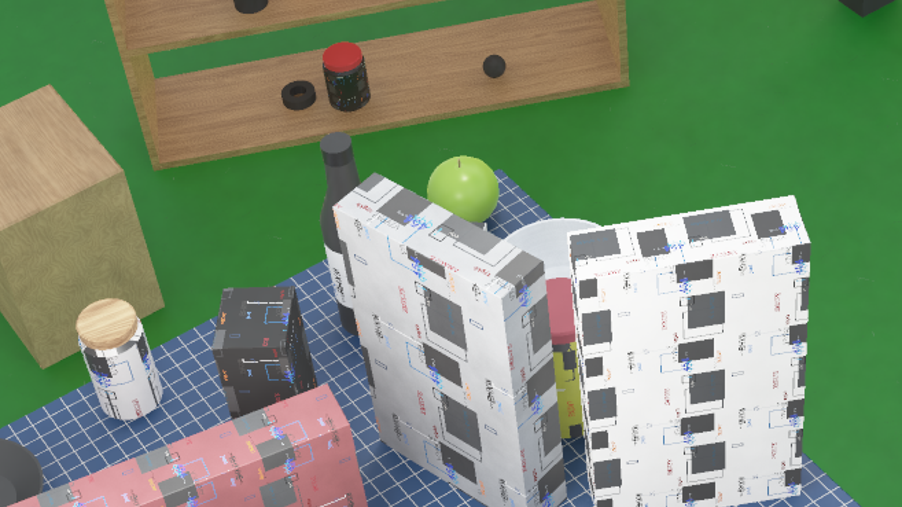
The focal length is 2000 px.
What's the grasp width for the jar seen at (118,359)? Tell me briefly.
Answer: I'd put it at 0.06 m.
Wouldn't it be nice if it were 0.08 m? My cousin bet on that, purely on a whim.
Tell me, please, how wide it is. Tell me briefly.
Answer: About 0.06 m across.
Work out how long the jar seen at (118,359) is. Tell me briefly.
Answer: That's around 0.12 m.
